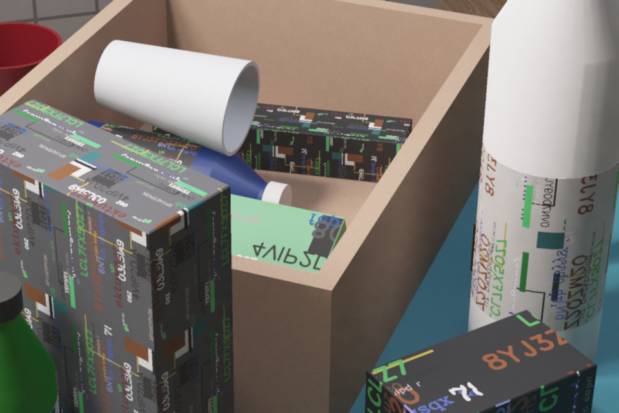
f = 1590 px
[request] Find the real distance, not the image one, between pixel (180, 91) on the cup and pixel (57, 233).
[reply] 32.5 cm
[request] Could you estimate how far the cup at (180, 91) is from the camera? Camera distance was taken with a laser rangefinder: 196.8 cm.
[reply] 196.8 cm
